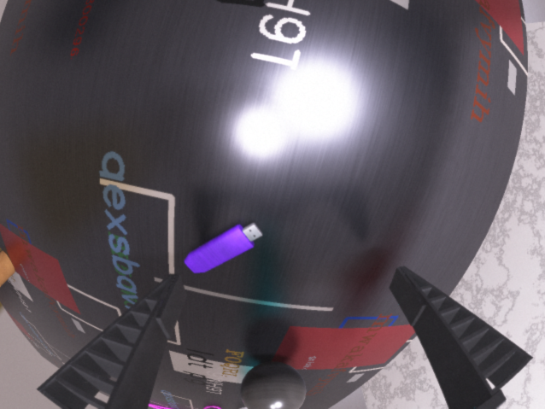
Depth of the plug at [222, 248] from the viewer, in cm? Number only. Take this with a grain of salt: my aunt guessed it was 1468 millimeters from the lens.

10.9

